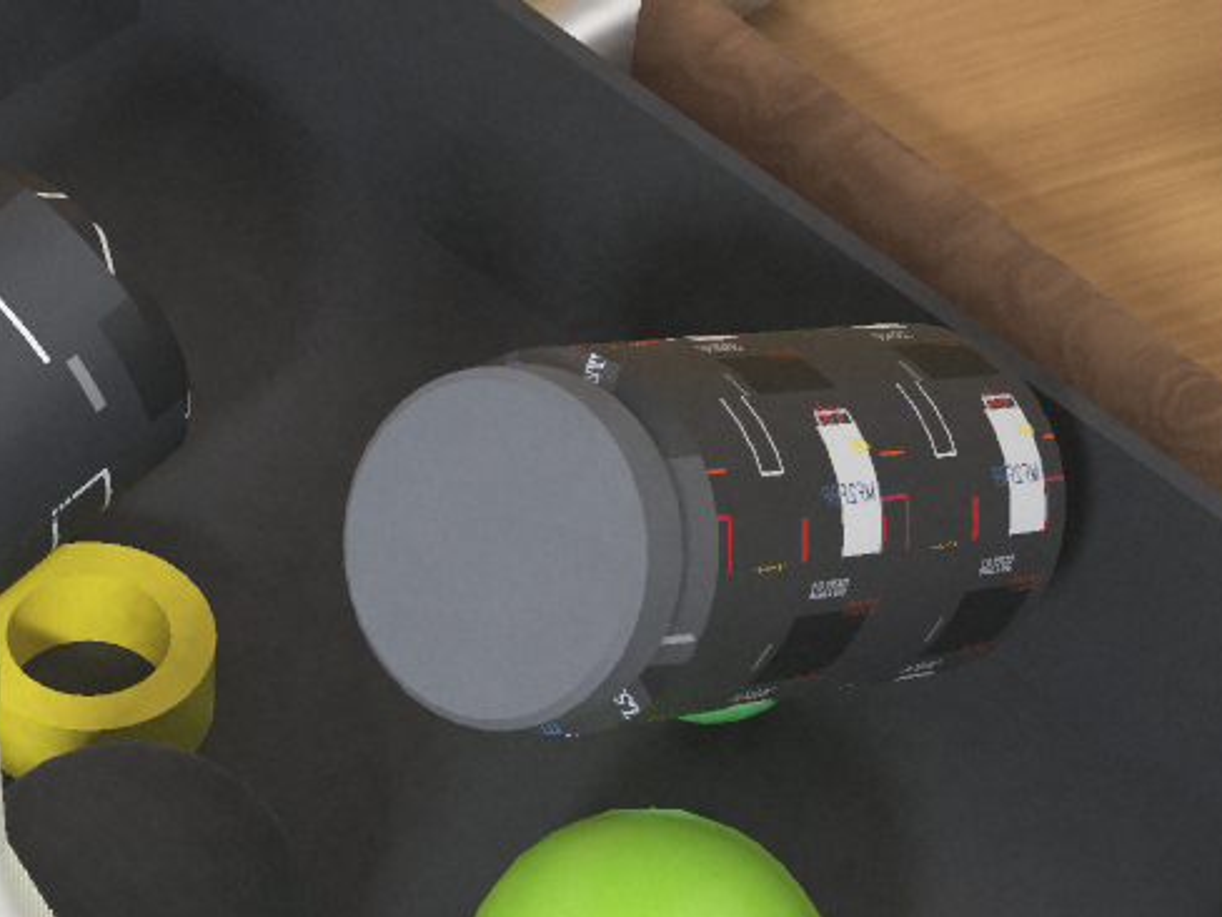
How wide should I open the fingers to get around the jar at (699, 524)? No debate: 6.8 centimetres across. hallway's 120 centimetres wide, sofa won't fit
6.8 centimetres.
